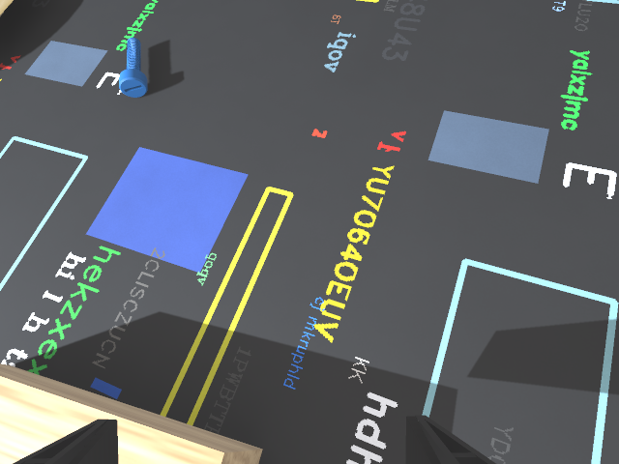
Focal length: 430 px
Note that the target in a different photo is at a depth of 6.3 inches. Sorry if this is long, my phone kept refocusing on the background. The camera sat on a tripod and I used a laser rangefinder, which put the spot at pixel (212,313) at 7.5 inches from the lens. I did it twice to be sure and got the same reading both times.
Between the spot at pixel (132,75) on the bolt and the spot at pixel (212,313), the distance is 5.7 inches.
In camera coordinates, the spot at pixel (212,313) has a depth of 7.5 inches.
